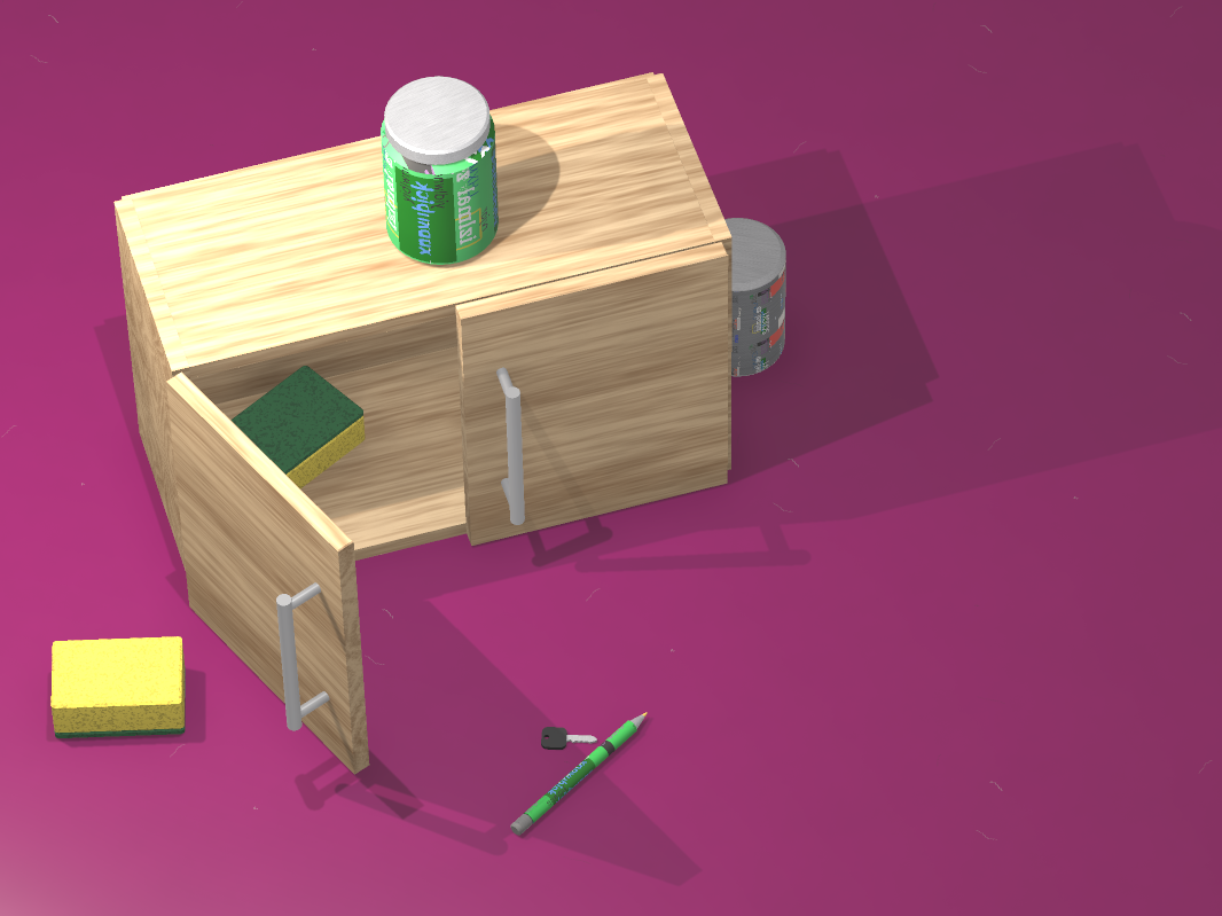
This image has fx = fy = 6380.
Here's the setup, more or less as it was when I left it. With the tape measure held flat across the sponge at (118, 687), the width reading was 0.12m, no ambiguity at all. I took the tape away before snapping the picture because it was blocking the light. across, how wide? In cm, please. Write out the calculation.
Physical span = 12.0 cm (given)
No estimate is needed, so the answer is 12.0 cm.
